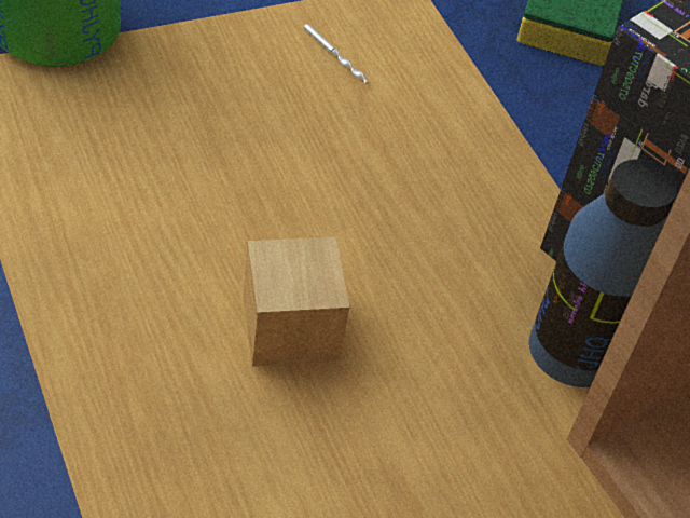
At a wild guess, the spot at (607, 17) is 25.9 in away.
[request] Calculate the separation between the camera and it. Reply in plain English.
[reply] Depth: 32.3 in.
